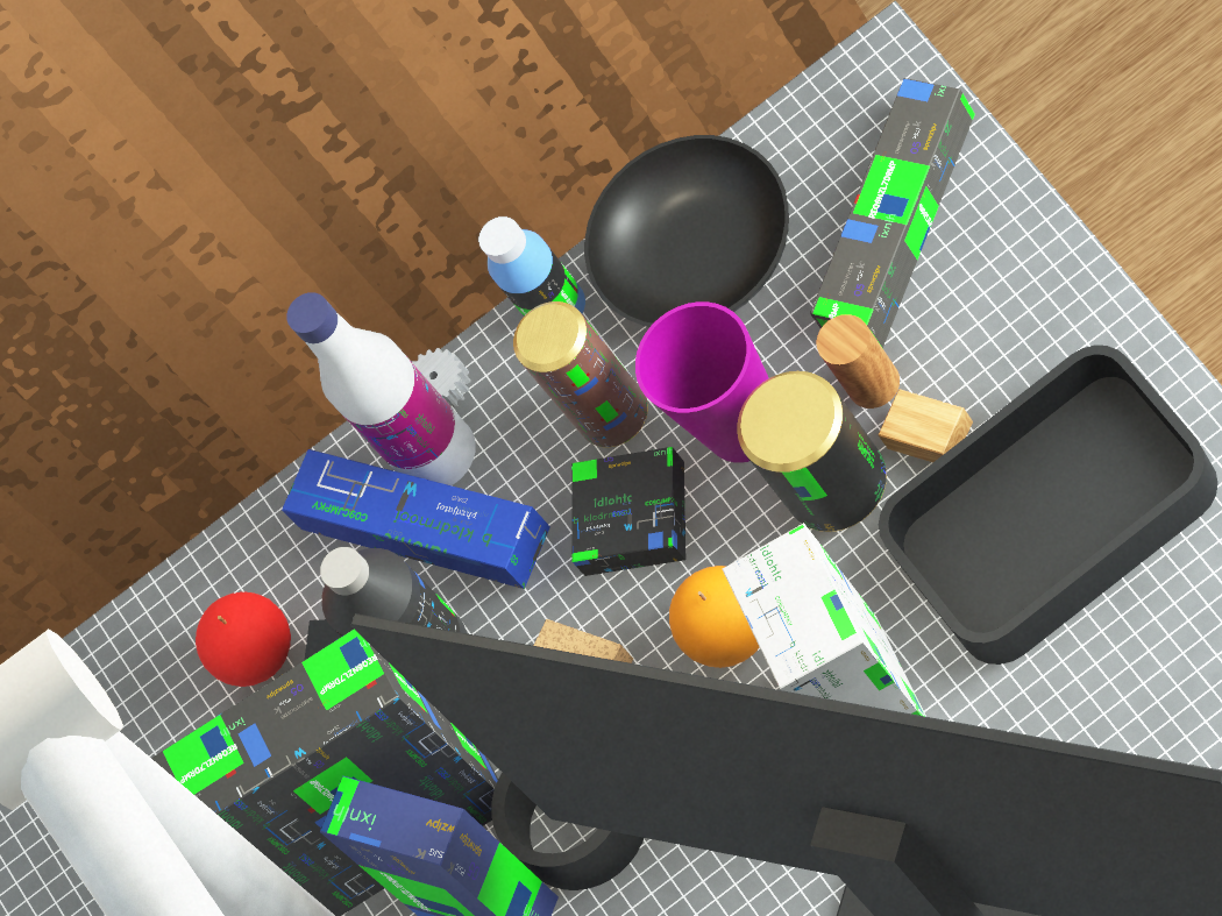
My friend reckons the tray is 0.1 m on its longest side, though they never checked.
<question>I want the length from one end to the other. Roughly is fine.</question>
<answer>0.2 m</answer>
